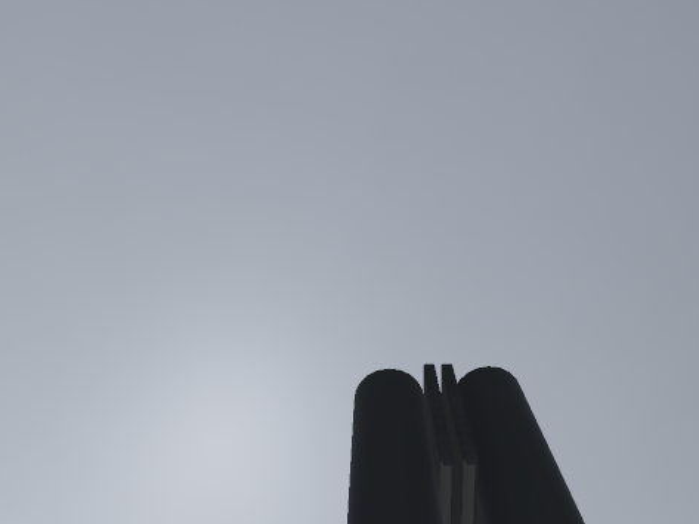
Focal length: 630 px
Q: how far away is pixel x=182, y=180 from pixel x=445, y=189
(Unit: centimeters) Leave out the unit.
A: 8.4
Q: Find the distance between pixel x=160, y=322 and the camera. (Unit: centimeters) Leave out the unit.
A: 21.6
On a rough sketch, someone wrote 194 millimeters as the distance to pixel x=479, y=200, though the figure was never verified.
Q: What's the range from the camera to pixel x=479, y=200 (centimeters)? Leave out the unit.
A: 20.5
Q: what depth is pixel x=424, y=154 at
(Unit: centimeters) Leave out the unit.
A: 20.1
